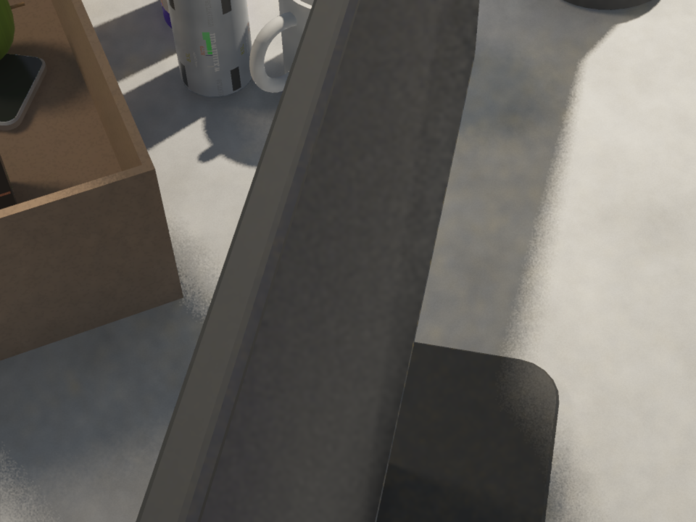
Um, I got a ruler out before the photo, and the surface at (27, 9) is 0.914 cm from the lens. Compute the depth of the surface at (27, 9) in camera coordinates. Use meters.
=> About 0.914 m, going by the photo. Is 0.914 cm a typo?
